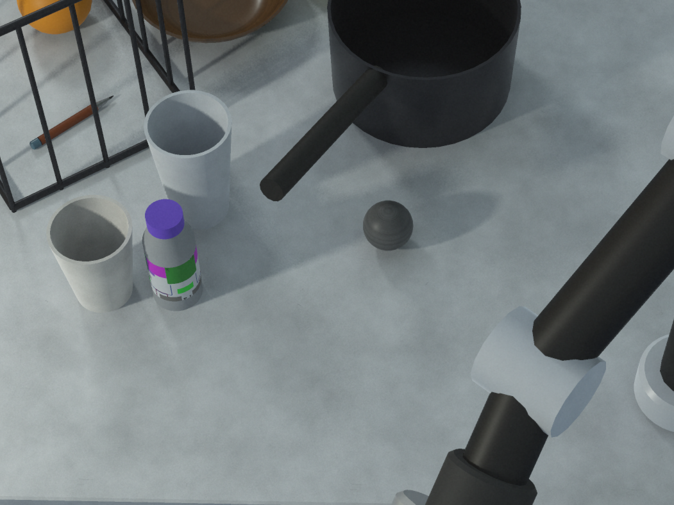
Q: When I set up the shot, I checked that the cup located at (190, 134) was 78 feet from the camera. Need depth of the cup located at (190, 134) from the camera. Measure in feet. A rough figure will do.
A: 78 feet can't be right. It looks like about 4 feet.
